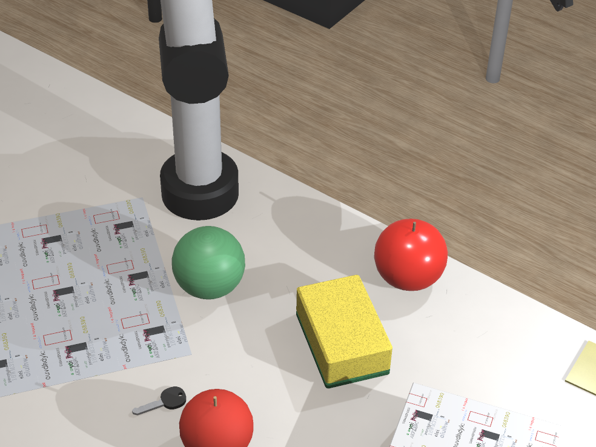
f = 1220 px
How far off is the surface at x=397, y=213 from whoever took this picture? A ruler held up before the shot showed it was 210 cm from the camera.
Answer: 210 cm.
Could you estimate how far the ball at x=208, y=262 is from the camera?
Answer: Approx. 105.1 cm.
